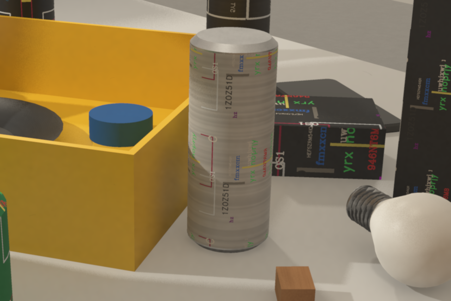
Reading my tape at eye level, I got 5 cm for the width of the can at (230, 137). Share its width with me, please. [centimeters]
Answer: 5 centimeters
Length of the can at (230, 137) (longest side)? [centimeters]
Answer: Around 13.5 centimeters
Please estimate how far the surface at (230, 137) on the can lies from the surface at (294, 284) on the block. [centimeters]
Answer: Around 9.2 centimeters
